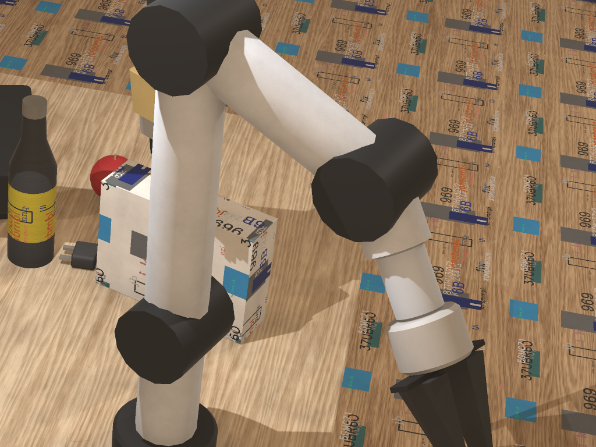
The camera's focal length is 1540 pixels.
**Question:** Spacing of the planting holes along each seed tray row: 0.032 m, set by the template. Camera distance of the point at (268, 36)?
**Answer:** Roughly 3.89 m

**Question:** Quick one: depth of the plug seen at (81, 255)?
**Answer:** Roughly 1.98 m

